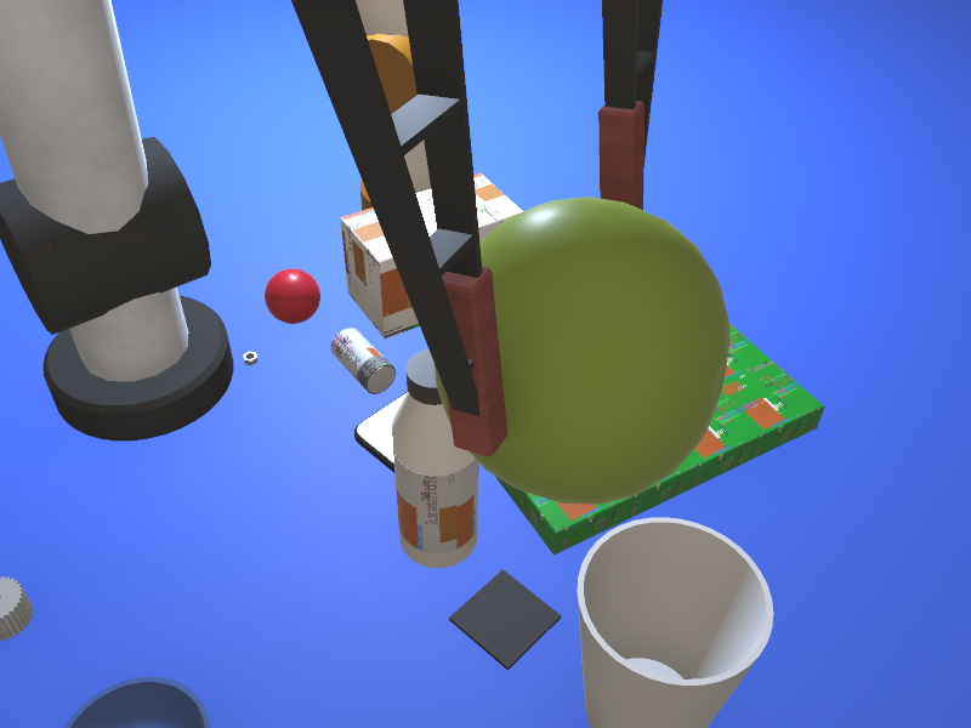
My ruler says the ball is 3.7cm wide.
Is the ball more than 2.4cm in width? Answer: yes
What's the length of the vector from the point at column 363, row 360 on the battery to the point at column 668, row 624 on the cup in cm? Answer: 26.2cm
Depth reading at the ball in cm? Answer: That's 66.1cm.
